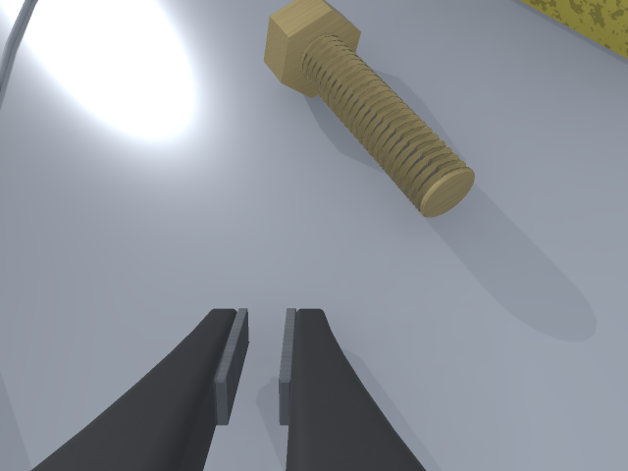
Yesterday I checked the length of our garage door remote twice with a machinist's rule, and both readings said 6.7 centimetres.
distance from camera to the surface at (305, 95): 15.6 centimetres.
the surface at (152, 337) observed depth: 13.1 centimetres.
